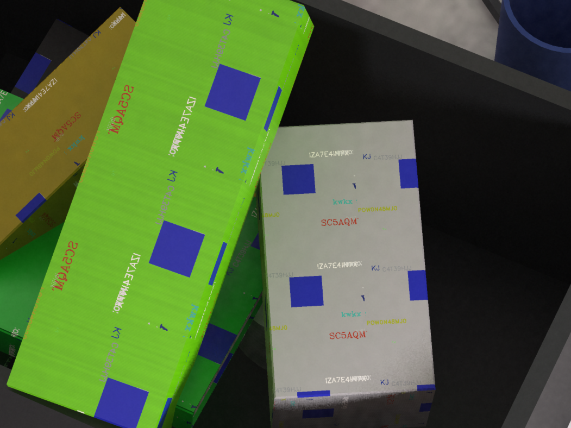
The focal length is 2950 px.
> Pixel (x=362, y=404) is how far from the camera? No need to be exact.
Looks like 1.4 m.
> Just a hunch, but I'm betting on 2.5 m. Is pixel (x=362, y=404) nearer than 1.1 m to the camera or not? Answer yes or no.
no
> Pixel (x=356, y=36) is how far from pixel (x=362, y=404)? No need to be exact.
Looks like 0.2 m.
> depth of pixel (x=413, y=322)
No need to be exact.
It's 1.4 m away.
